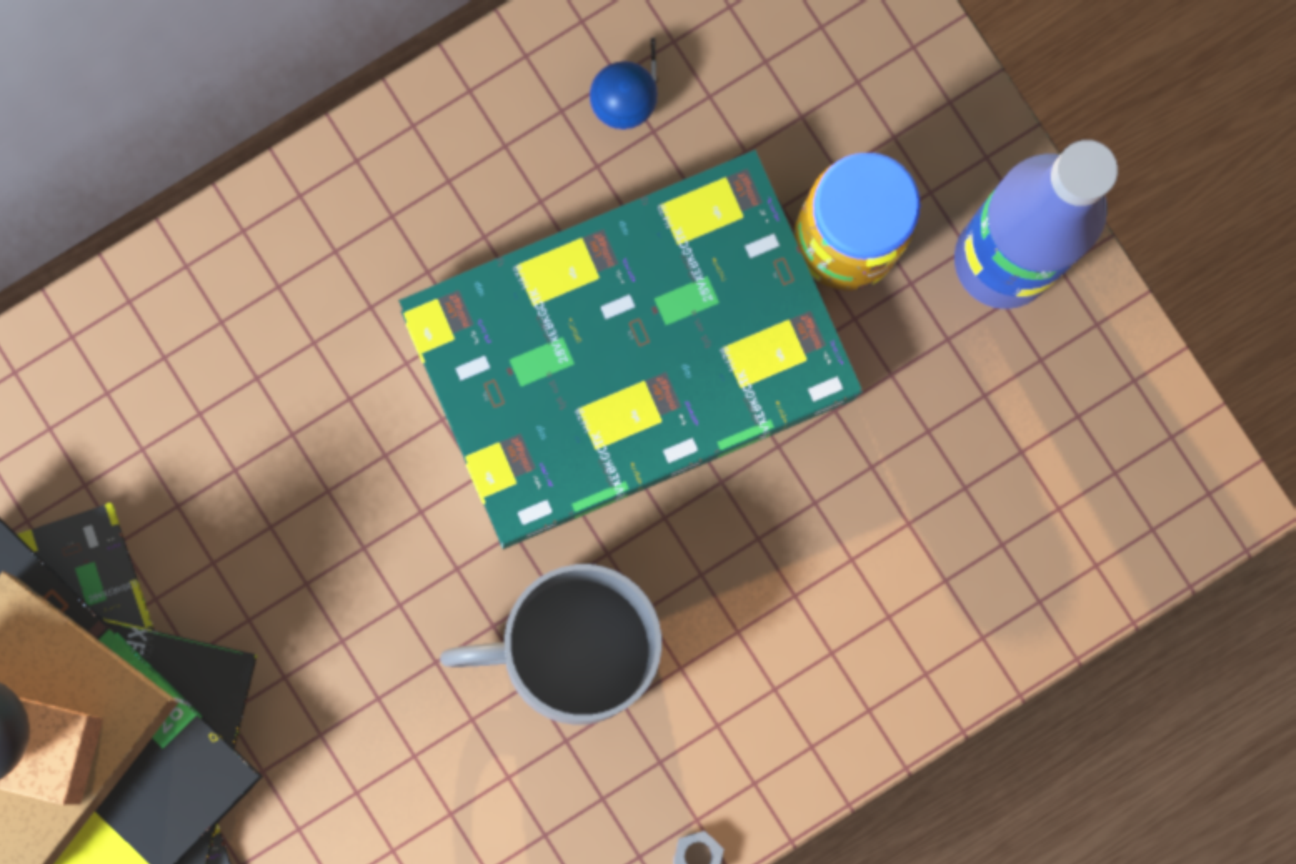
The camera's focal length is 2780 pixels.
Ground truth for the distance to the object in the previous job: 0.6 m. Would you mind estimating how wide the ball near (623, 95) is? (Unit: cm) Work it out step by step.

Distance ≈ 160.9 cm
Edge pixels: (590, 95), (657, 95)
Apparent span = 657 - 590 = 67 px
True span = distance · apparent span / focal length = 160.9 · 67 / 2780 = 3.9 cm
